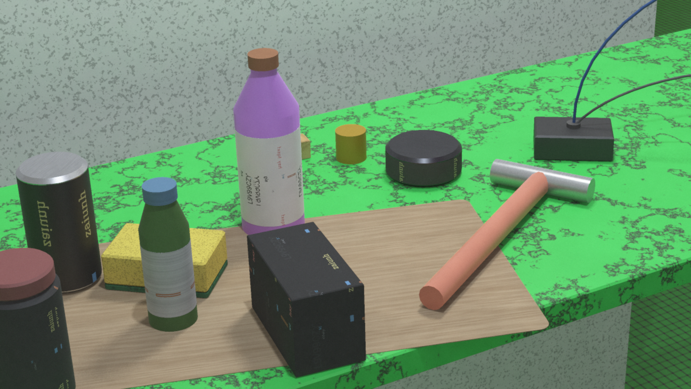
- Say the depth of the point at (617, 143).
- 1471 mm.
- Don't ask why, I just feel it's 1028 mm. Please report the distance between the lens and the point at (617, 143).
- 1471 mm.
